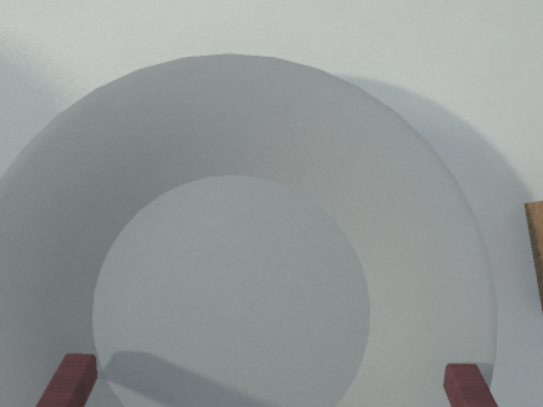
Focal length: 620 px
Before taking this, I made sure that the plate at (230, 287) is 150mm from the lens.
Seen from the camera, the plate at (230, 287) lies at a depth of 150mm.
